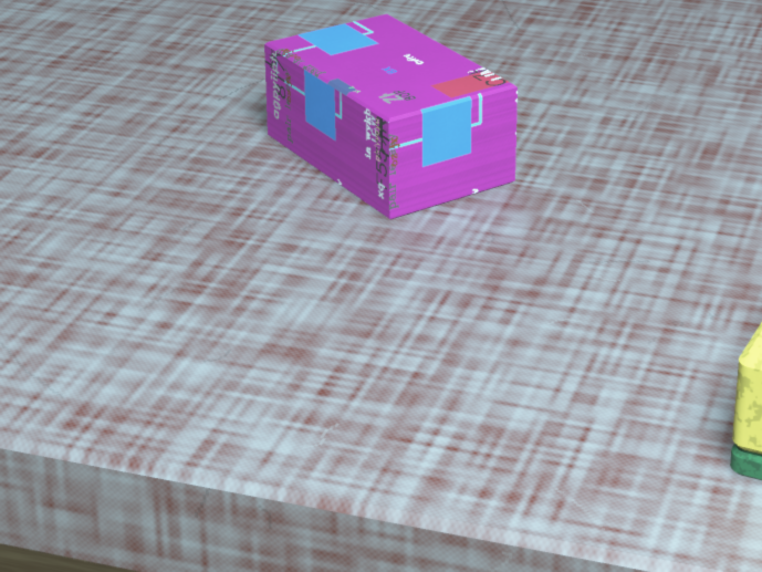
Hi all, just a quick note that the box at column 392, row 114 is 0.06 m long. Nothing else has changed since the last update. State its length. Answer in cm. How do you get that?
True span ≈ 6.0 cm (from the question)
So the length is 6.0 cm.
